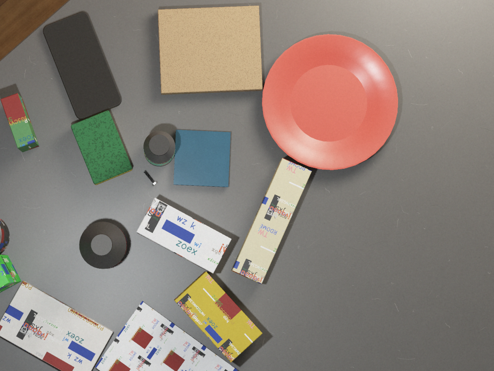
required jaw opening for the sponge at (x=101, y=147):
0.06 m
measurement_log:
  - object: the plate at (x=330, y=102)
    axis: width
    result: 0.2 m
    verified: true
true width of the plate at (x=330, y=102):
0.2 m
